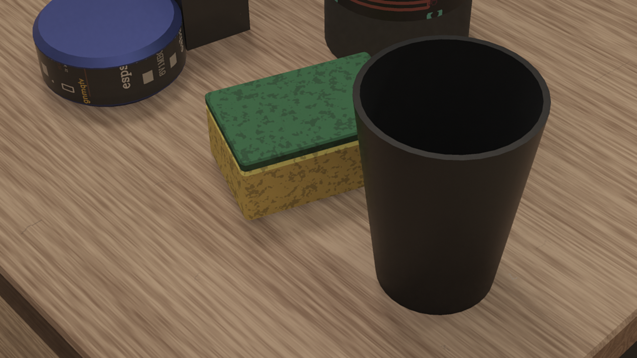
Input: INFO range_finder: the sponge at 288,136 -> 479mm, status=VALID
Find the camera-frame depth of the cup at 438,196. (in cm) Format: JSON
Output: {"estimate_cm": 39.2}
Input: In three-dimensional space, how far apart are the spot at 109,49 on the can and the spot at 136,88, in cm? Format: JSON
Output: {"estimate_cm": 2.4}
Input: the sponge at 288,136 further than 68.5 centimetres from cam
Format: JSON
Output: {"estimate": false}
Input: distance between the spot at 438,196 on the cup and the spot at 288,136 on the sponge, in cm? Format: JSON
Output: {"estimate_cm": 10.7}
